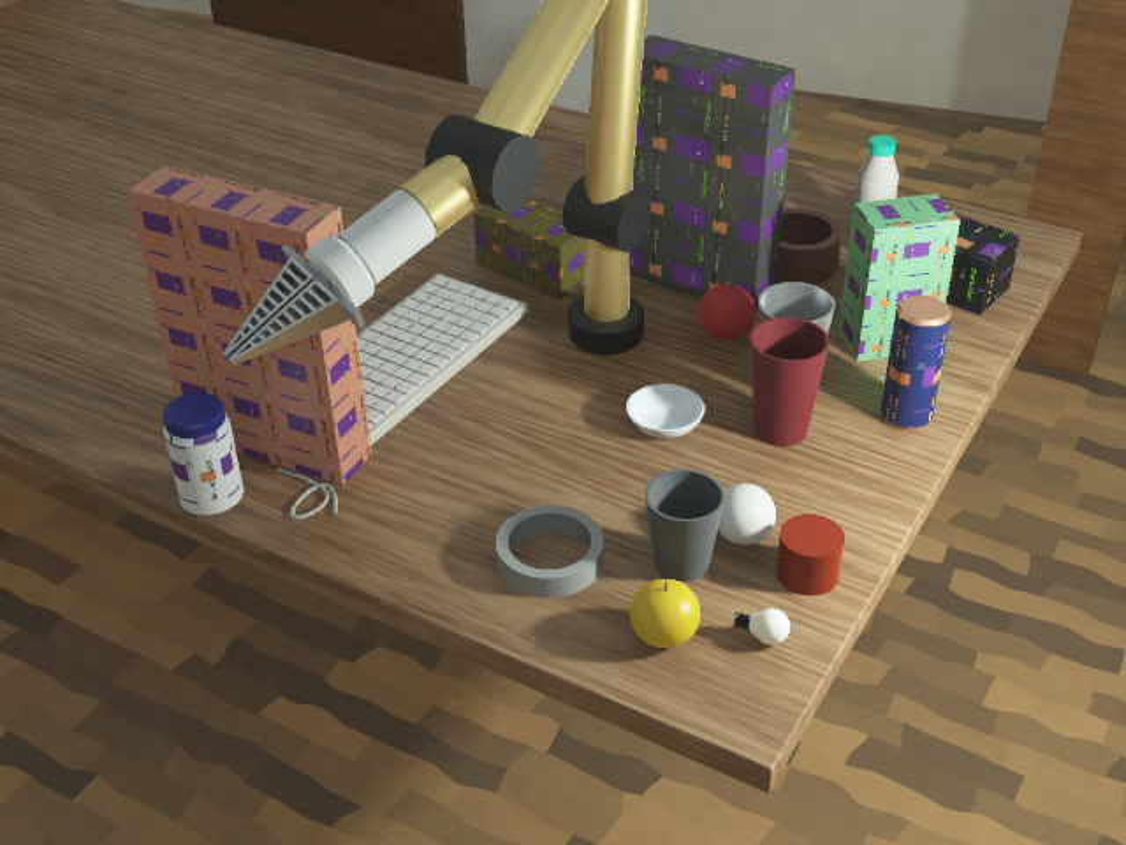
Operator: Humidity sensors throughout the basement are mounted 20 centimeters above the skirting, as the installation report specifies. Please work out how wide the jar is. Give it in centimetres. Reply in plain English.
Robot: The physical width of the jar comes out to 6 centimeters.
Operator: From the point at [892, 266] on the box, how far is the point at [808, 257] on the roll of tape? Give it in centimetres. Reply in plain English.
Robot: The 3D distance between the point at [892, 266] on the box and the point at [808, 257] on the roll of tape comes to 18 centimeters.
